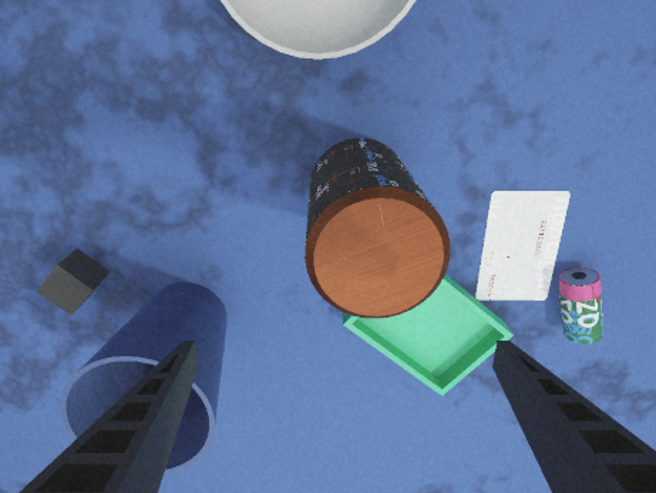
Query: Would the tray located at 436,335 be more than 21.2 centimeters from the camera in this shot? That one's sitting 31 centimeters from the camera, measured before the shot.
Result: yep
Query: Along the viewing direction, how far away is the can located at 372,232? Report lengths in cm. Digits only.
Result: 17.1
